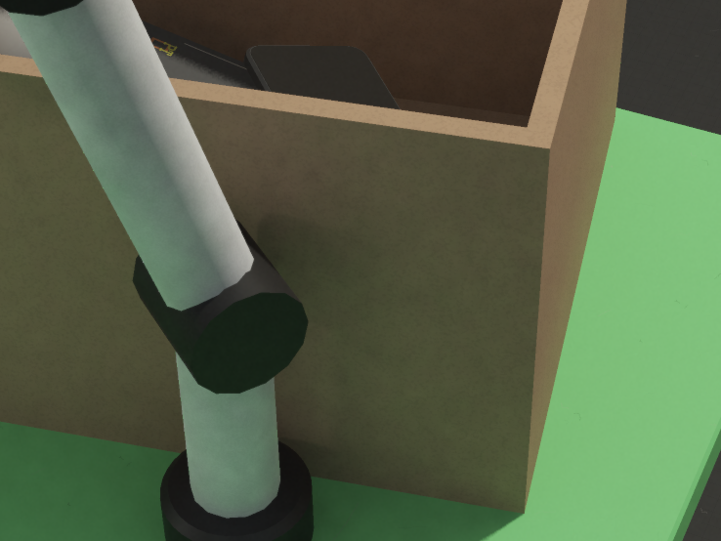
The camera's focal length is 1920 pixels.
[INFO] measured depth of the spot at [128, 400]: 91 cm
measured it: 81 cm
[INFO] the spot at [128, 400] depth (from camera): 81 cm
